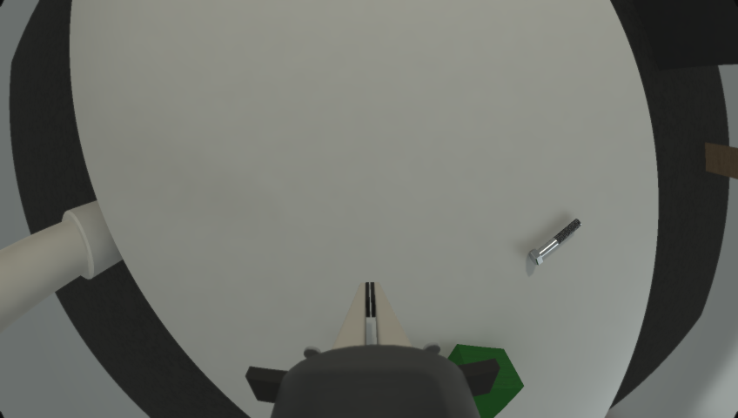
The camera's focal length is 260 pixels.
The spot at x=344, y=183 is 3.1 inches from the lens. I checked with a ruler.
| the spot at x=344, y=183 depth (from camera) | 3.1 inches |
